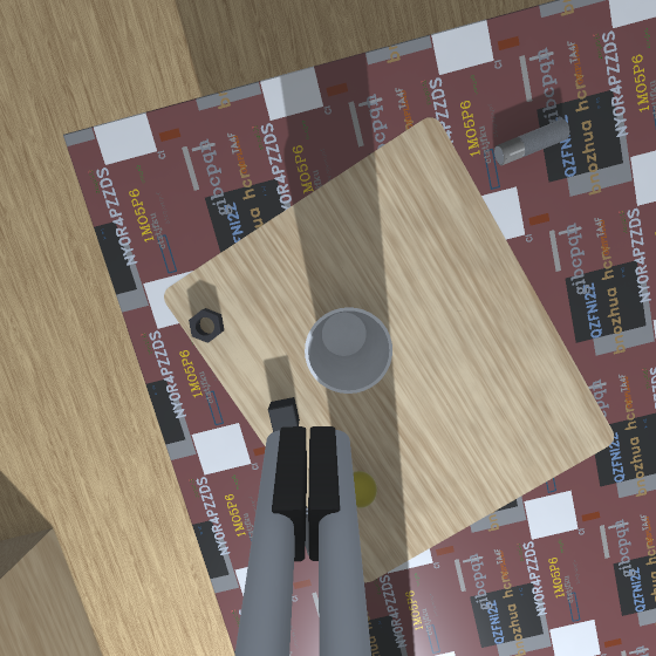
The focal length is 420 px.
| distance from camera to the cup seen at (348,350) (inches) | 19 |
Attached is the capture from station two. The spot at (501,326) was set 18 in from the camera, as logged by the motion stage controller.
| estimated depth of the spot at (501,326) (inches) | 18 |
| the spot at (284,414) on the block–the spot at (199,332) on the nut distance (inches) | 5 |
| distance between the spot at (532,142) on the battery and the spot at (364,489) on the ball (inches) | 15 |
